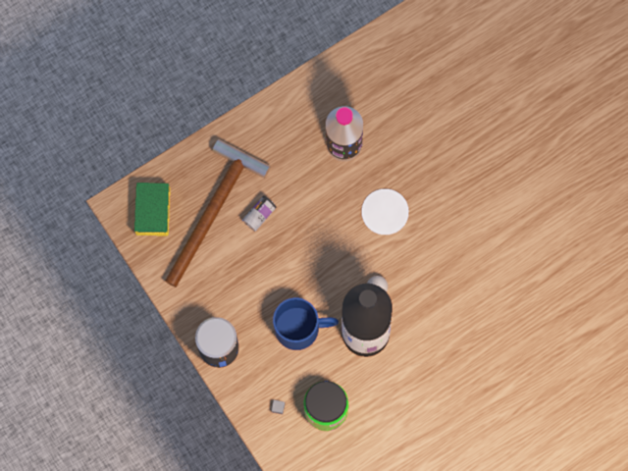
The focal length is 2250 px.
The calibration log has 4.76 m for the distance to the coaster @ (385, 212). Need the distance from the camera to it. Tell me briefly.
The answer is 4.76 m.
